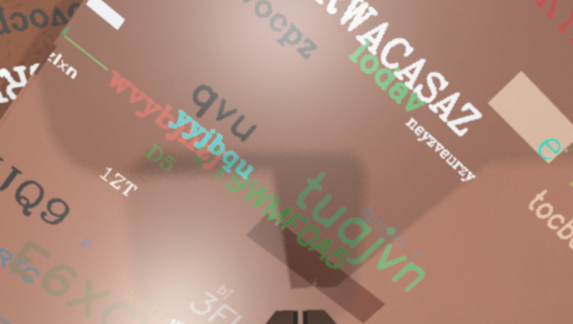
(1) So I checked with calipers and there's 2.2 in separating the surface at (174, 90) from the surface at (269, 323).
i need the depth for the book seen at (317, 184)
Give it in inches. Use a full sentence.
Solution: The camera depth at the book seen at (317, 184) is 4.9 in.
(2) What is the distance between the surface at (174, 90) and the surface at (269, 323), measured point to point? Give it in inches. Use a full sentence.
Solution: The 3D distance between the surface at (174, 90) and the surface at (269, 323) comes to 2.2 in.
